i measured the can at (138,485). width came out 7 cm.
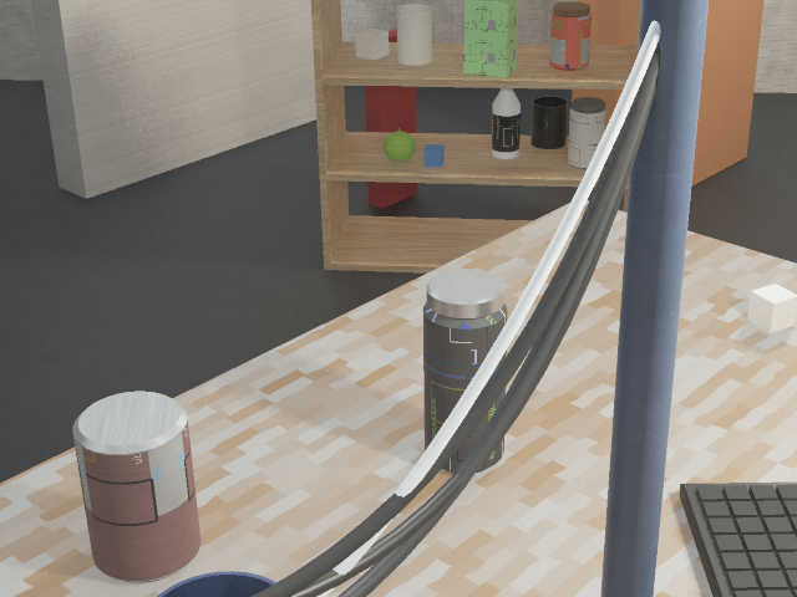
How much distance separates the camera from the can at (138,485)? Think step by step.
True size ≈ 7.0 cm (from the question)
Opposite edges: (82, 495), (193, 478)
Size in pixels = √((193 − 82)² + (495 − 478)²) = 112 px
Focal length ≈ 1260 px
Depth = focal length × true size / size in pixels = 1260 × 7.0 / 112 = 78.8 cm
